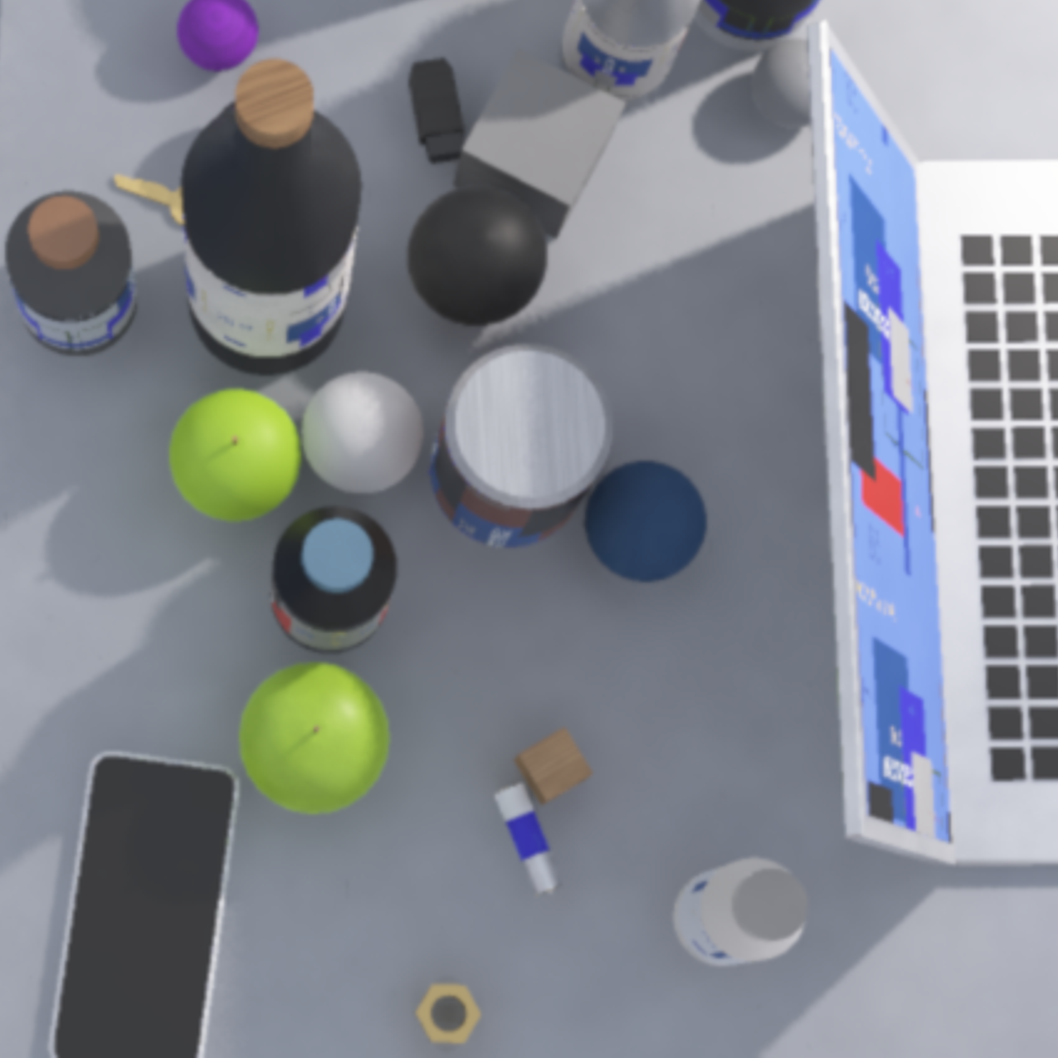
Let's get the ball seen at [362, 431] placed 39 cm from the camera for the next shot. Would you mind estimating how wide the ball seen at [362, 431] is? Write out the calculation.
Depth ≈ 131.6 cm
Edges: (302, 433), (421, 433)
Size in pixels = 421 − 302 = 119 px
Focal length ≈ 2850 px
Physical size = depth × size in pixels / focal length = 131.6 × 119 / 2850 = 5.5 cm
